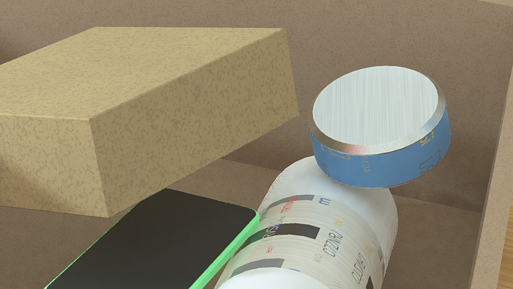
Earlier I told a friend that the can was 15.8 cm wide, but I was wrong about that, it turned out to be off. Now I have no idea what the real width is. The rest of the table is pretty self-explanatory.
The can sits 94.3 cm from the camera.
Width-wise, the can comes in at 8.3 cm.
